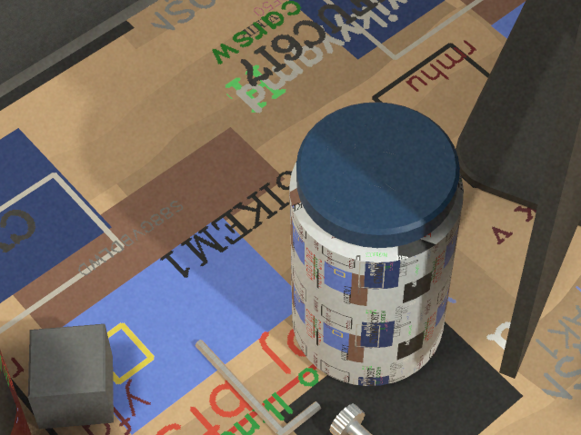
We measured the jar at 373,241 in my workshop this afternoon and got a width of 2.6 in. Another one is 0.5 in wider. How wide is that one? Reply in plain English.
That would be 3.1 in.
